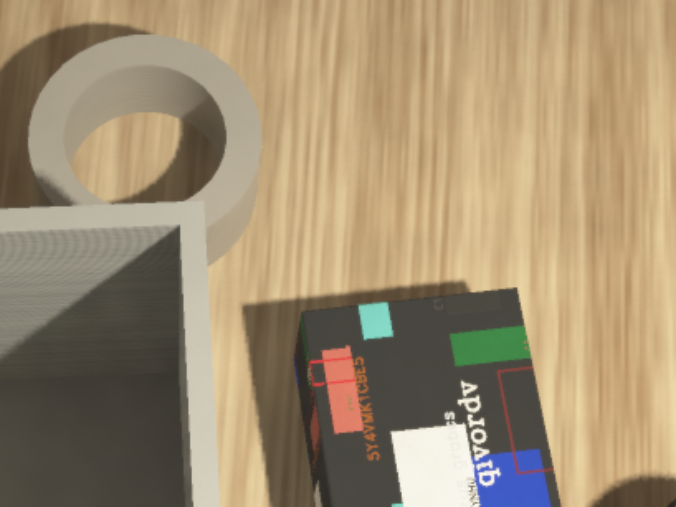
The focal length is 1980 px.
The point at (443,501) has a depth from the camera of 85 cm.
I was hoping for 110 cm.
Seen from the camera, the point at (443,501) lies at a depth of 85 cm.
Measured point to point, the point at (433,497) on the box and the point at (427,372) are 6 cm apart.
